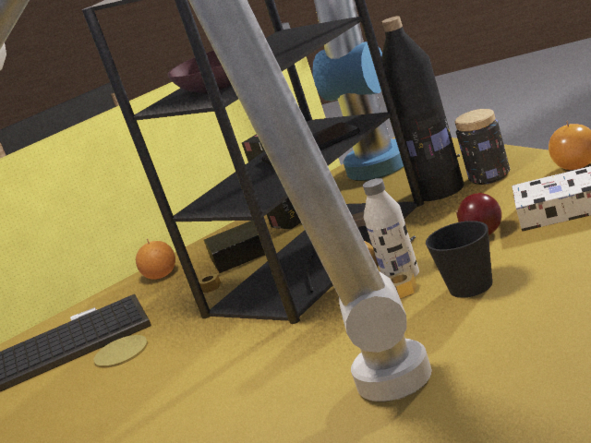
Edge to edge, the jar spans 0.07 metres.
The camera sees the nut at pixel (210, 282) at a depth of 1.72 metres.
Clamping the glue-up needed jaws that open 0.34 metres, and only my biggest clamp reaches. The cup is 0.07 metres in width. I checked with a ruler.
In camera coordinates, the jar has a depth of 1.68 metres.
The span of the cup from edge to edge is 0.07 metres.
